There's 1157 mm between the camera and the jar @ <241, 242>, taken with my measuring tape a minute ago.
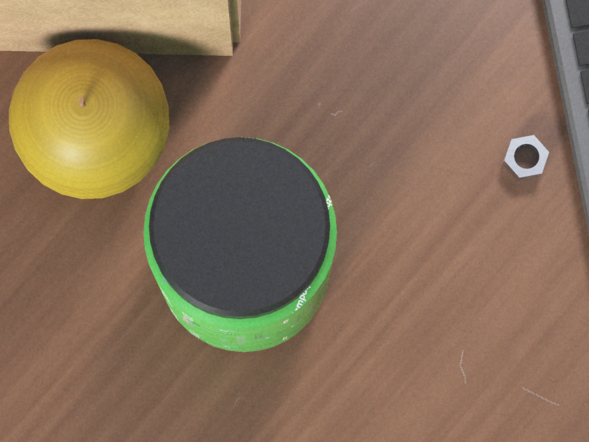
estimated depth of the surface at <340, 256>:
1351 mm
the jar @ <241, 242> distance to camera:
1157 mm
